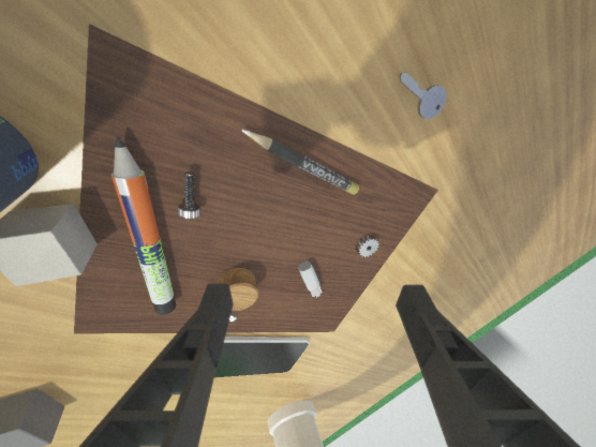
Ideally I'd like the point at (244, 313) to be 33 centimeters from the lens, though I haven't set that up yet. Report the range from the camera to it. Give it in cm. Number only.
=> 26.2
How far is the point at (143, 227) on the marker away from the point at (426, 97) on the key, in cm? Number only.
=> 22.4
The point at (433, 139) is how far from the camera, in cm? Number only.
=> 22.2
